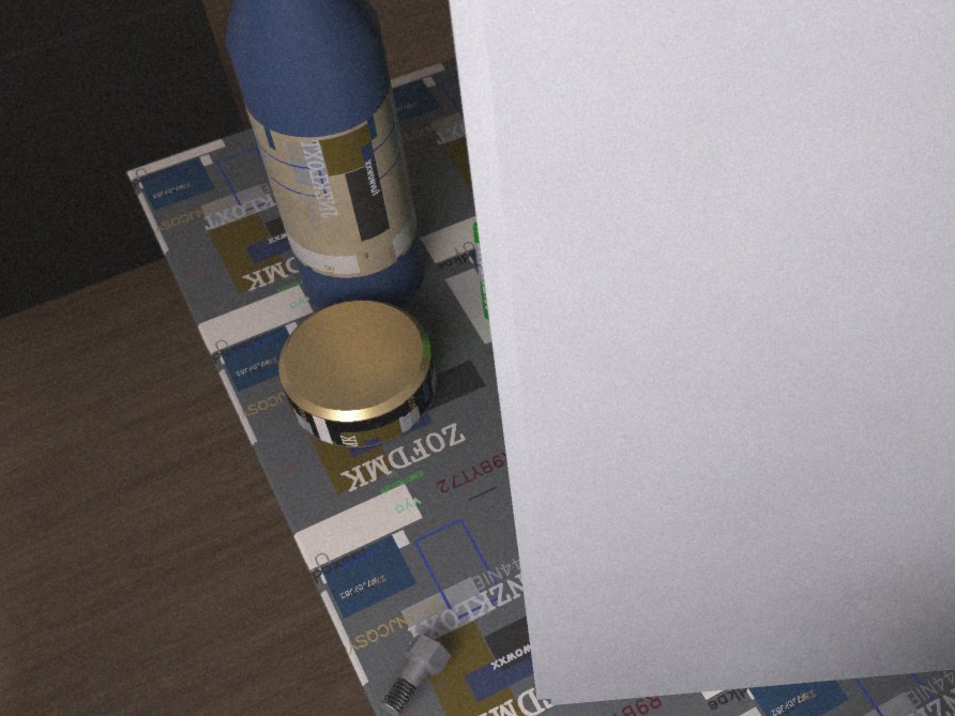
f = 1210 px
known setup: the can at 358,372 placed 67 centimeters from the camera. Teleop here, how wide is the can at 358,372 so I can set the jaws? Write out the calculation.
Distance from the camera = 67.0 cm (from the question)
Edges: (285, 391), (432, 355)
Apparent size = √((432 − 285)² + (391 − 355)²) = 151 px
Actual size = distance from the camera × apparent size / focal length = 67.0 × 151 / 1210 = 8.4 cm
